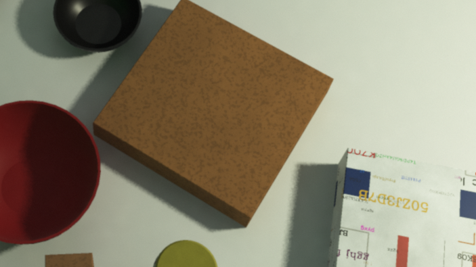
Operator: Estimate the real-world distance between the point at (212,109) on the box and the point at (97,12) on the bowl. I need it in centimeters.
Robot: 21
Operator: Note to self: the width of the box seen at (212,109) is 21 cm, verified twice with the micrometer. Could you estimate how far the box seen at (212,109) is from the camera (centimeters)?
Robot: 107
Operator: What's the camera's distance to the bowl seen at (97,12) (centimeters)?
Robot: 118
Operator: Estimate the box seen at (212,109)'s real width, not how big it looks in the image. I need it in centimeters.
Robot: 21
